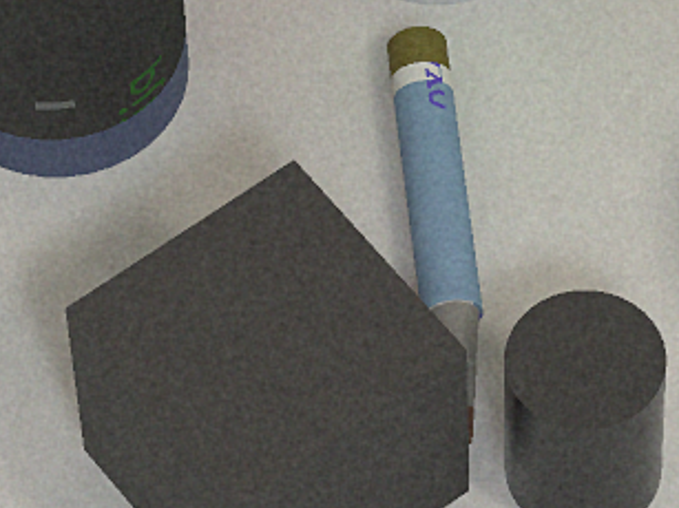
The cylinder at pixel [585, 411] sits 1.11 meters from the camera.
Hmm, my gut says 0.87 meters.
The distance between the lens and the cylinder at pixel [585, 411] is 1.11 meters.
